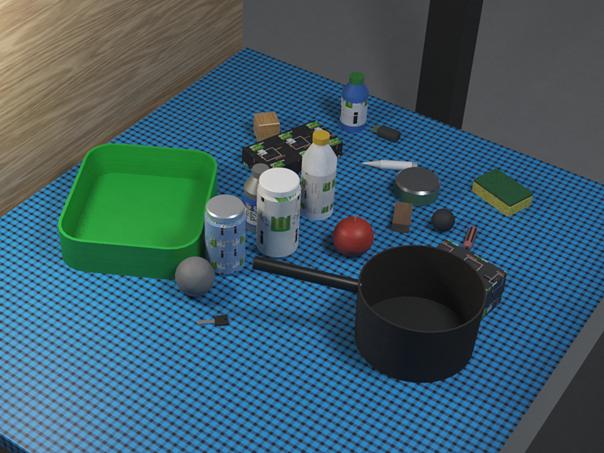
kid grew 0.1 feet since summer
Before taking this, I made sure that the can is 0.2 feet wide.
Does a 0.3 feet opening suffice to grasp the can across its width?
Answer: yes
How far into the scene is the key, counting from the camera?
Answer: 4.2 feet
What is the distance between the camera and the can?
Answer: 4.8 feet
